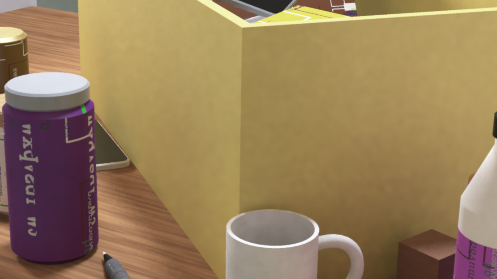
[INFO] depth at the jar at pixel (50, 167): 0.787 metres
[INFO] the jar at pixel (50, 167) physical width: 0.073 metres
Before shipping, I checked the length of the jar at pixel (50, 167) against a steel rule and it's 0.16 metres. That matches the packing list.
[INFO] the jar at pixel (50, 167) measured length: 0.16 metres
